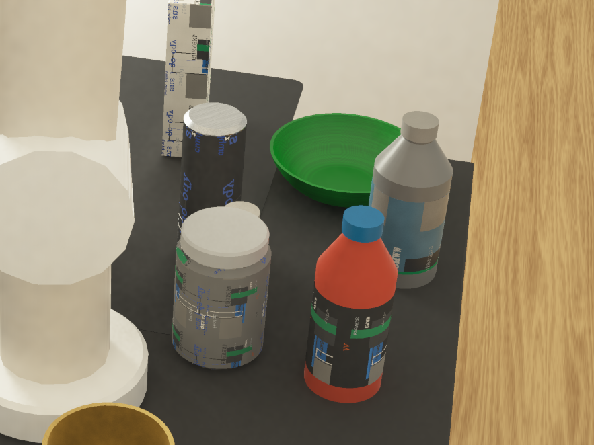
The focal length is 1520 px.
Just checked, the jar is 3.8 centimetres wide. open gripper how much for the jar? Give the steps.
Physical size ≈ 3.8 cm (from the question)
No estimate is needed, so the answer is 3.8 cm.
